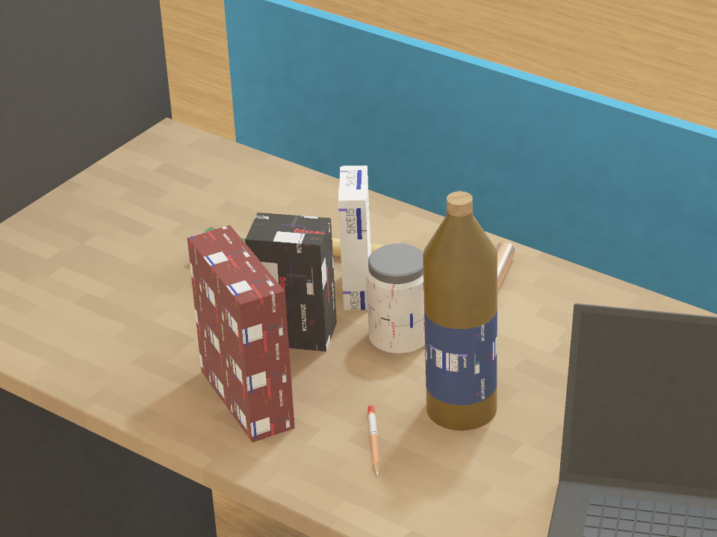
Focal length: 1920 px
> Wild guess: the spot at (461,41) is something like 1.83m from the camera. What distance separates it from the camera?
It's about 5.23m away.
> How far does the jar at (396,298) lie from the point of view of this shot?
Roughly 2.44m.
